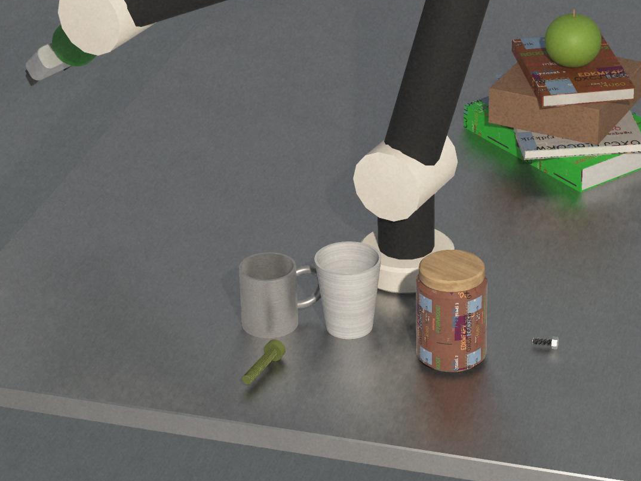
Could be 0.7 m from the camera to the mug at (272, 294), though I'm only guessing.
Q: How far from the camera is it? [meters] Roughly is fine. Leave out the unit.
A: 2.4
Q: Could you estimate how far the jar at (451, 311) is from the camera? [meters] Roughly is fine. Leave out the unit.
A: 2.3
